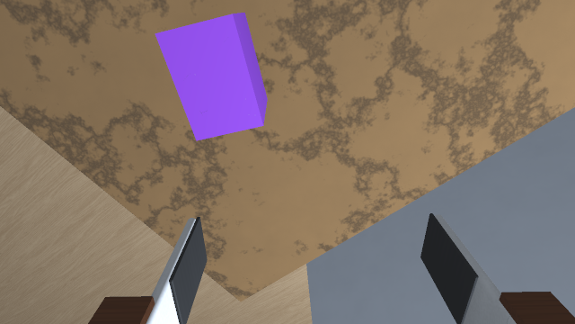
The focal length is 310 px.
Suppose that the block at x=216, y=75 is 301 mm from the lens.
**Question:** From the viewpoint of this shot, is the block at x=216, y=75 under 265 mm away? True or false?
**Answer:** false

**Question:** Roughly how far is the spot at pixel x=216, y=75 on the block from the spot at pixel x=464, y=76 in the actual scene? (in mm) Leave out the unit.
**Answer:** 325

